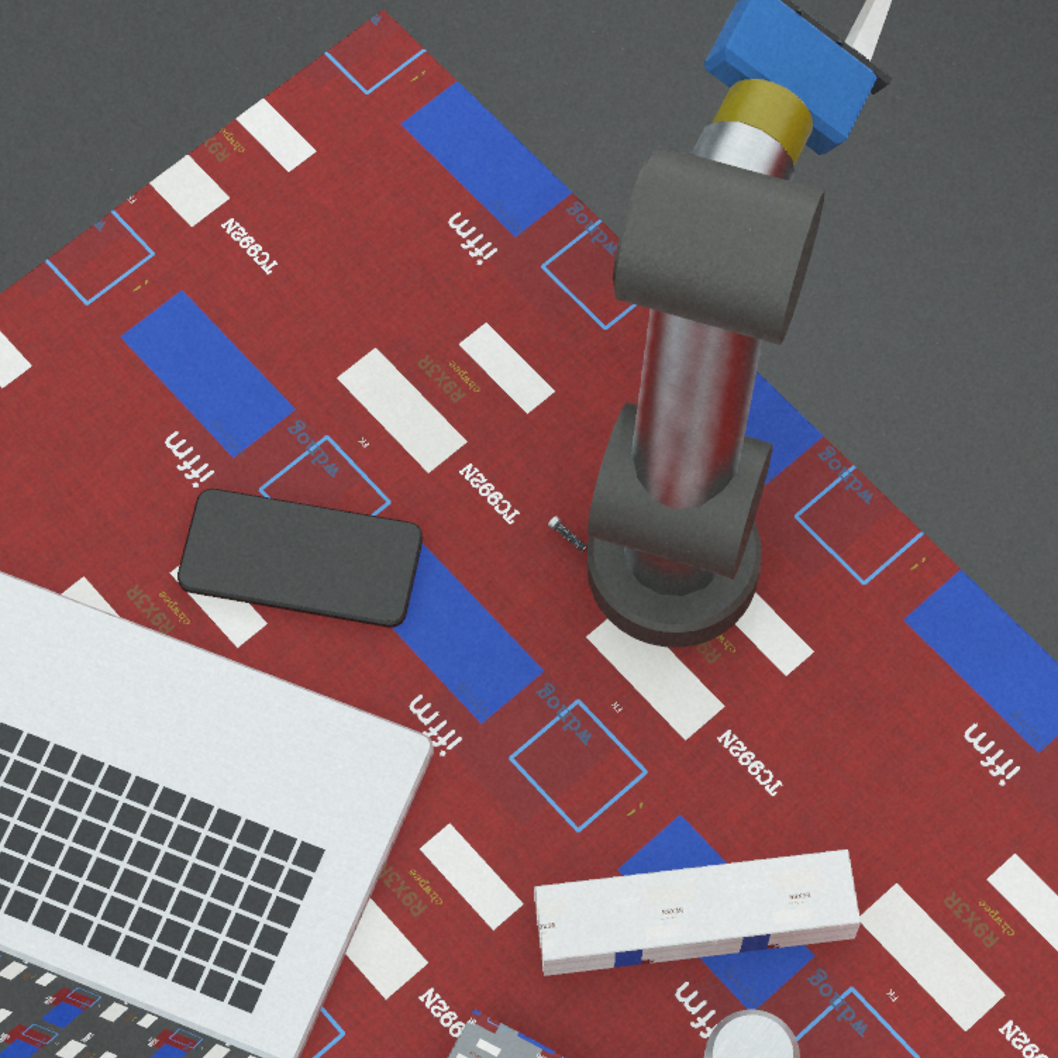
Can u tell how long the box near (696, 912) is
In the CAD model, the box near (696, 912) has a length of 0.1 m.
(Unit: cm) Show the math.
Actual size ≈ 10.0 cm (your figure)
No estimate is needed, so the answer is 10.0 cm.
